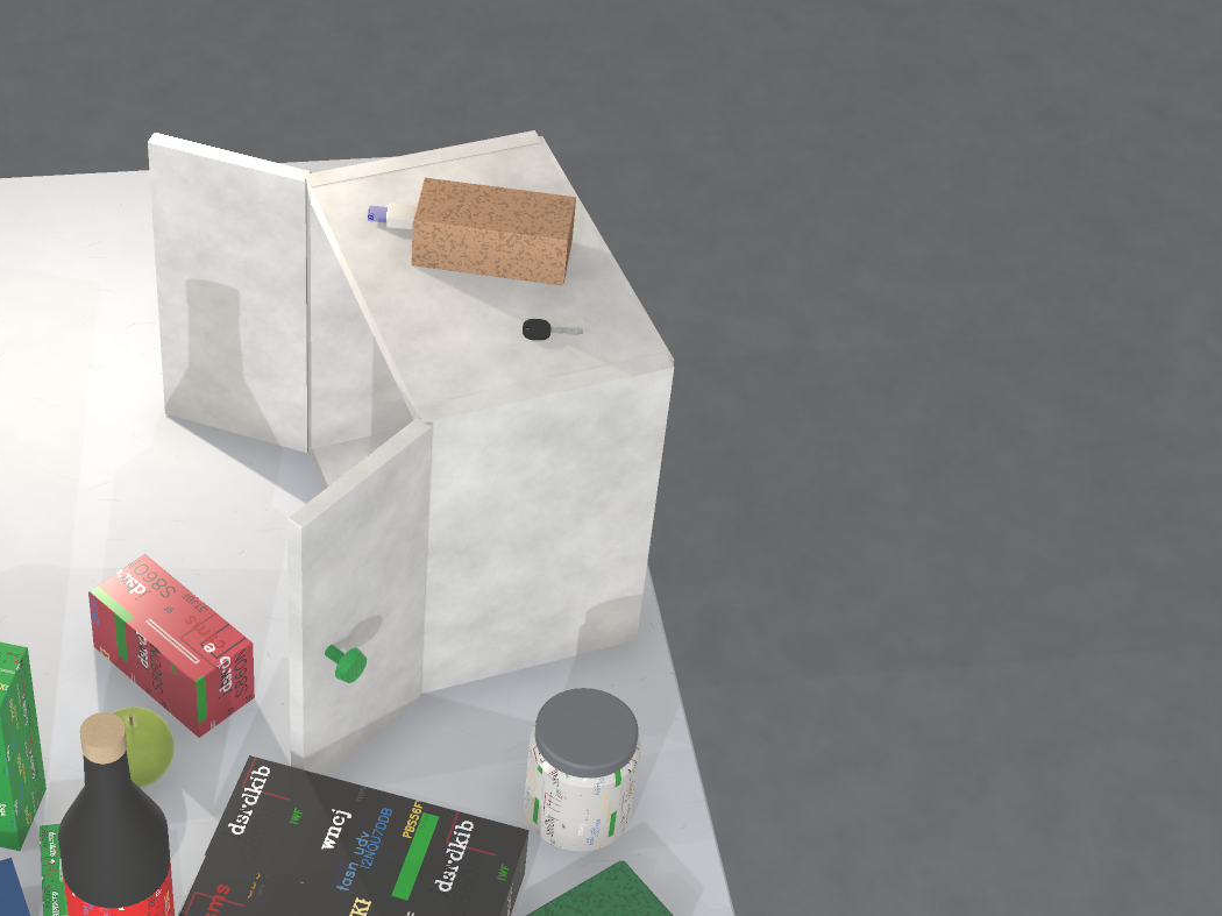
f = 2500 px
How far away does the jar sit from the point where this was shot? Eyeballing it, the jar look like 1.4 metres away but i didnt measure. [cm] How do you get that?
Physical size: about 12.8 cm
Edge pixels: (570, 850), (593, 690)
Size in the image = sqrt((593 - 570)^2 + (850 - 690)^2) = 162 px
Distance from the camera = focal length * physical size / size in the image = 2500 * 12.8 / 162 = 197.5 cm
